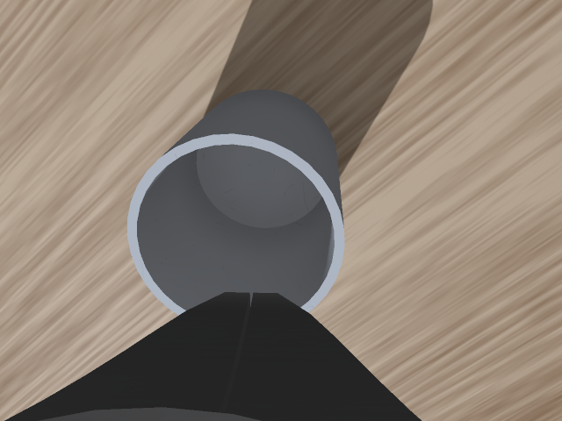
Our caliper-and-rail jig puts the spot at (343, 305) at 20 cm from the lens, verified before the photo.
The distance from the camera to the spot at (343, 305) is 20 cm.
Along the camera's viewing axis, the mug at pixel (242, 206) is 18.5 cm out.
